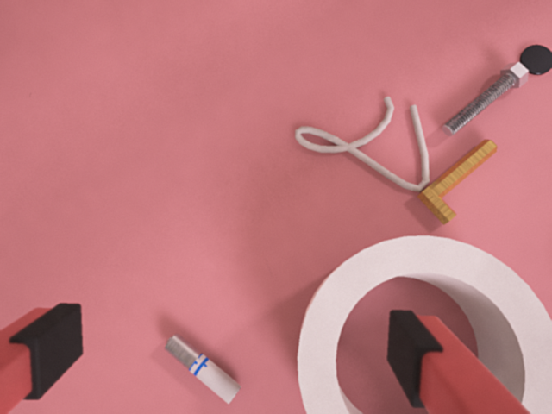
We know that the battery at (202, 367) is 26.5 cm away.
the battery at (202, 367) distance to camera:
26.5 cm
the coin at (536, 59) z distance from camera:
29.9 cm
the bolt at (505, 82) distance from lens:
28.8 cm
